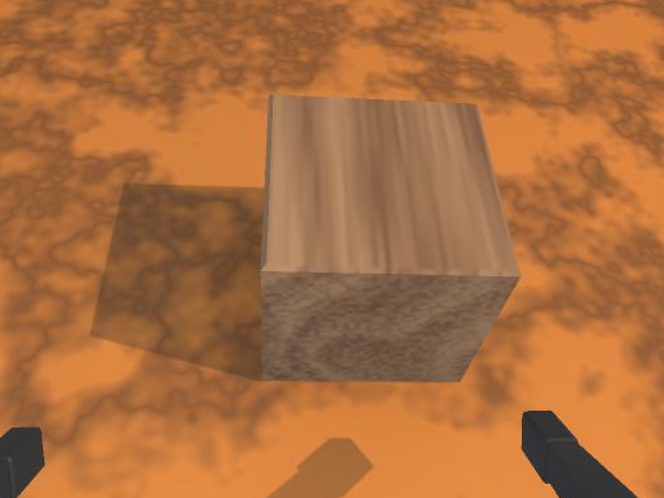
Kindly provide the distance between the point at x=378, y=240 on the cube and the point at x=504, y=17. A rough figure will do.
22 cm
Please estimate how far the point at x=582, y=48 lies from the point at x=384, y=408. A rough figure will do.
22 cm
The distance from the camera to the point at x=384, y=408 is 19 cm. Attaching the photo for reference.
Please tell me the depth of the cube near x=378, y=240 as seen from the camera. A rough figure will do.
15 cm
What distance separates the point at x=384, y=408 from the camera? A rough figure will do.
19 cm
